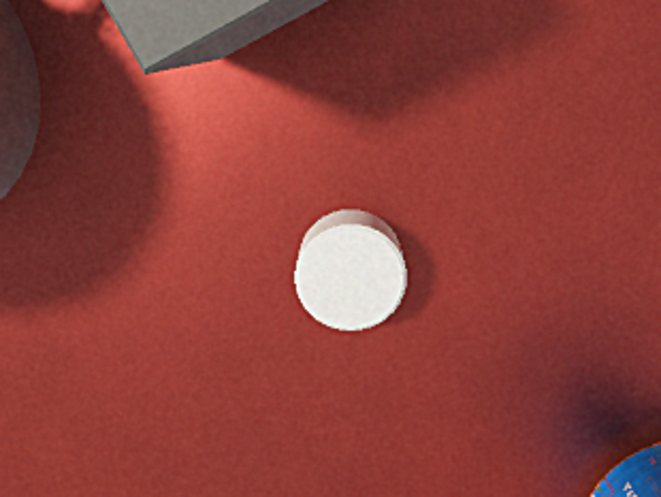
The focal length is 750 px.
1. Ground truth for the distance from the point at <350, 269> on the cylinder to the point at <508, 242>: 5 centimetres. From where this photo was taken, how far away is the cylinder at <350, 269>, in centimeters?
20 centimetres.
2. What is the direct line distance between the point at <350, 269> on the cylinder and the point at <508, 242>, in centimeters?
5 centimetres.
